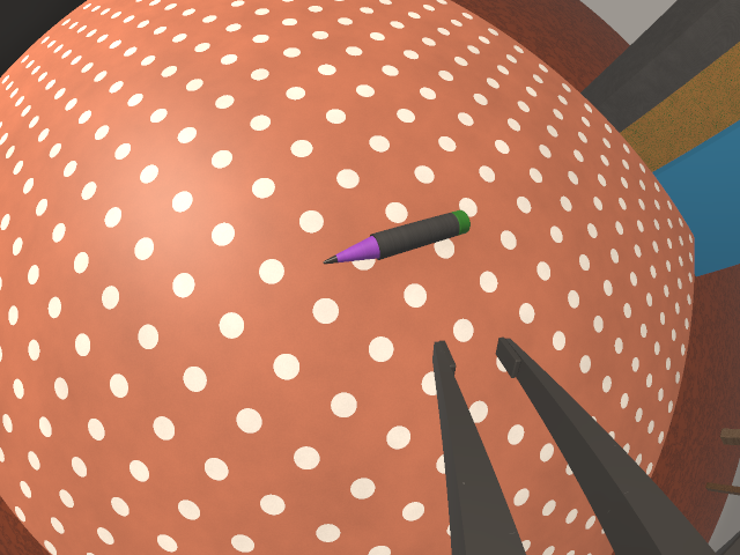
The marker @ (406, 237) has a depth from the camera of 16 centimeters.
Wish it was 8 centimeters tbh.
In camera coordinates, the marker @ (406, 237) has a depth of 16 centimeters.
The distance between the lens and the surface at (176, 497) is 12 centimeters.
